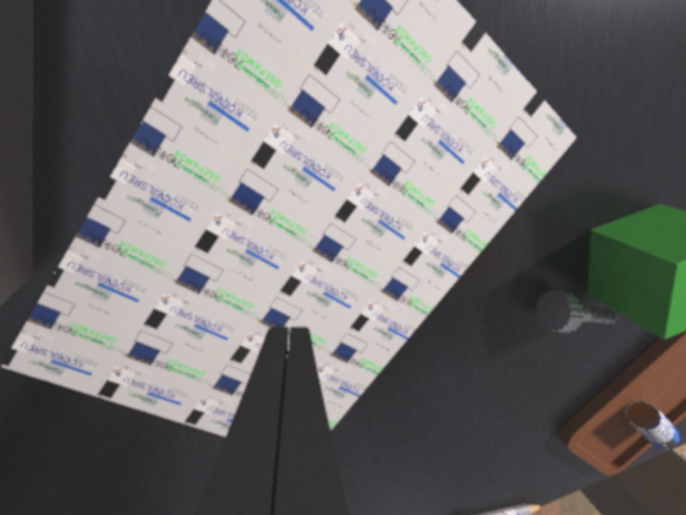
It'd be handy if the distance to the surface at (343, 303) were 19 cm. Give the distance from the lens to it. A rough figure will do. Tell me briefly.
The distance between the lens and the surface at (343, 303) is 24 cm.
